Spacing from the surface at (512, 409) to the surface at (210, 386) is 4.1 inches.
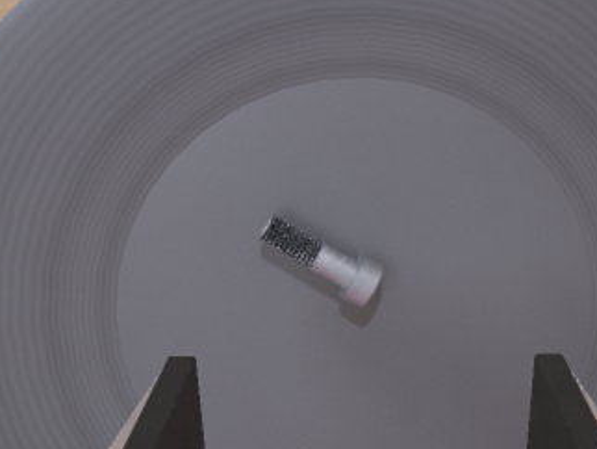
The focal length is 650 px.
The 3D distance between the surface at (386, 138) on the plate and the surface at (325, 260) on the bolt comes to 1.7 inches.
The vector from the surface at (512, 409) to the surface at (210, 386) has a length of 4.1 inches.
